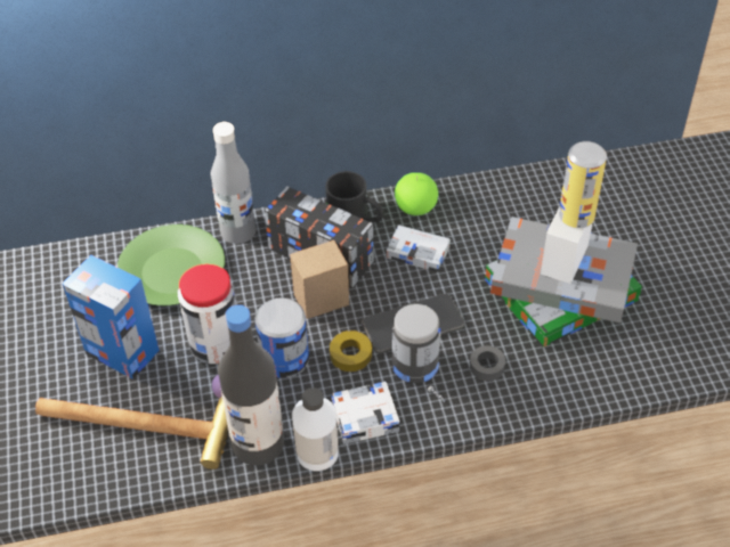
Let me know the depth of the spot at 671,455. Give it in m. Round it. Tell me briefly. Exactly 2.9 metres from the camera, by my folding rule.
The stated value is 2.9 metres.
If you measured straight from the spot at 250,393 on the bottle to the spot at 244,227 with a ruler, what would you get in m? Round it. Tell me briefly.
Straight line: 0.5 metres.
